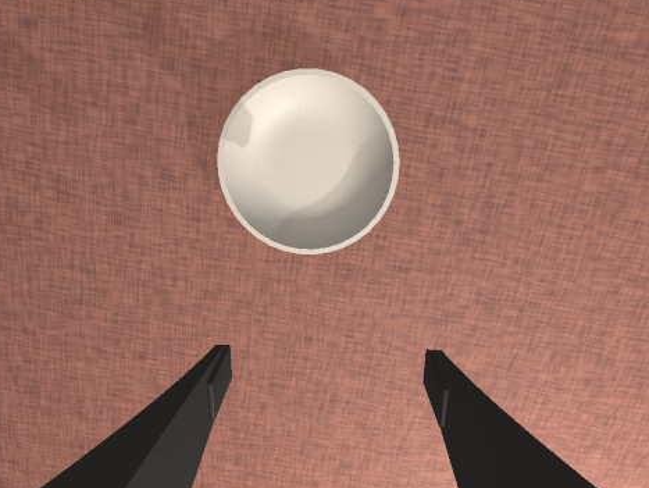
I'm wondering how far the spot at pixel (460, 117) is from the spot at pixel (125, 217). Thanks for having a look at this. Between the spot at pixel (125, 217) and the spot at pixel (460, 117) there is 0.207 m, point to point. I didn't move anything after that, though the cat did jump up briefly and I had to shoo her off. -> It's 0.207 m, as stated.
